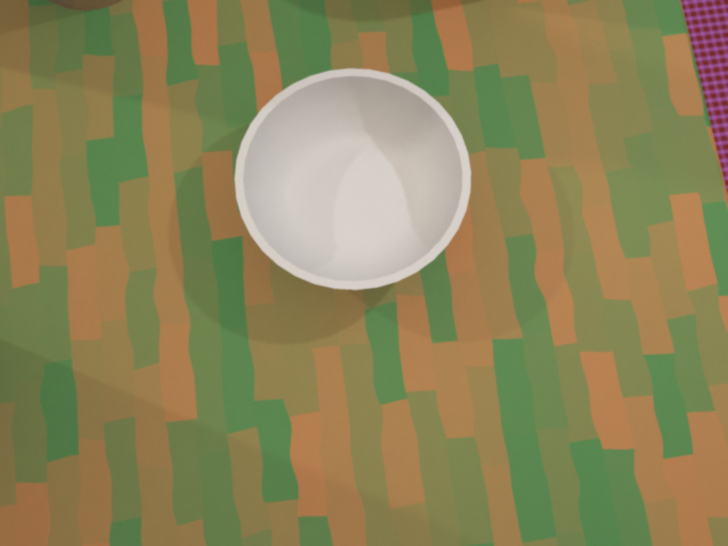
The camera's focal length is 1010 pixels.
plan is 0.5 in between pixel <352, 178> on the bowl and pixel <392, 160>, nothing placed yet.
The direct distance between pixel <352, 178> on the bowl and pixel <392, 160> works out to 0.7 in.
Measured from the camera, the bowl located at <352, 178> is 15 in away.
